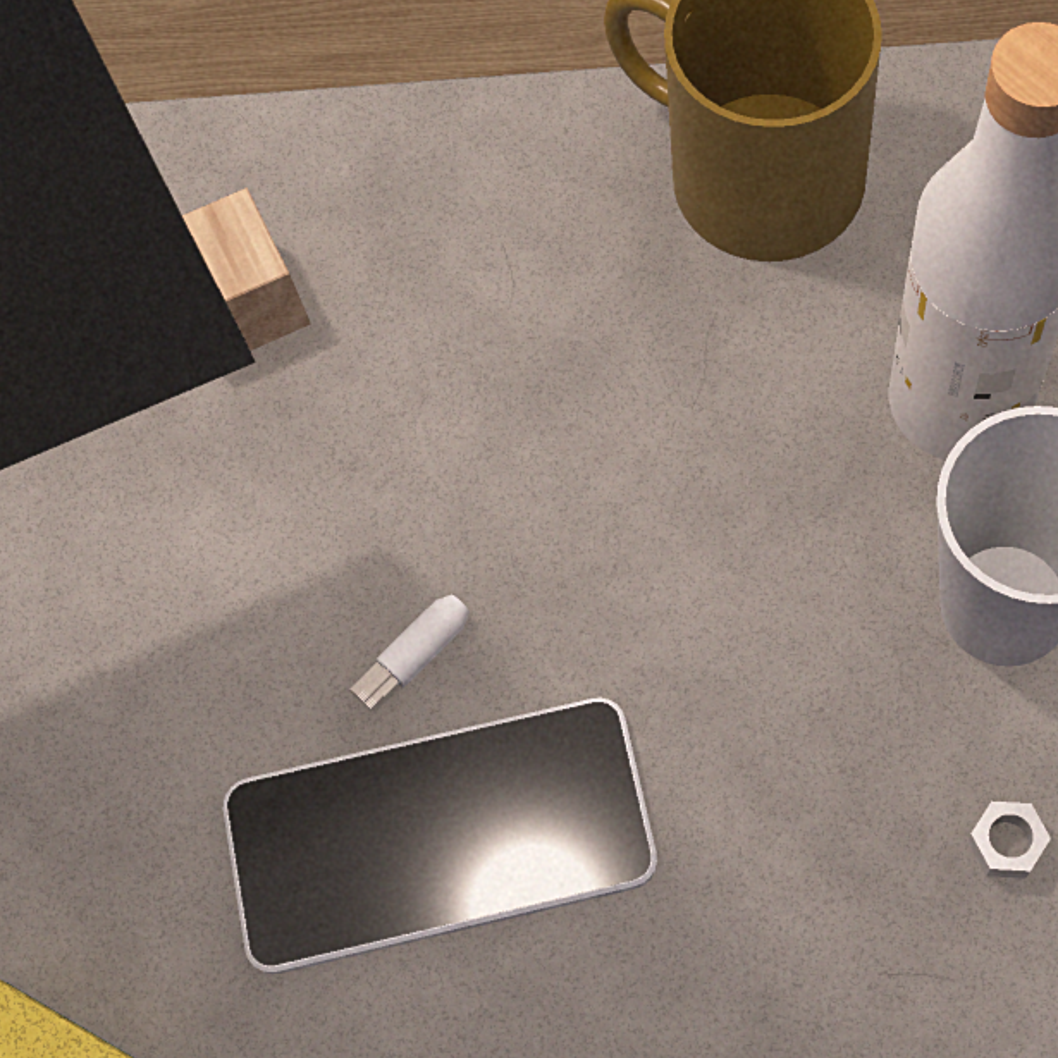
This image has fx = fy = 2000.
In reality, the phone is 8 cm wide.
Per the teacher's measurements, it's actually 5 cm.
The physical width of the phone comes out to 5 cm.
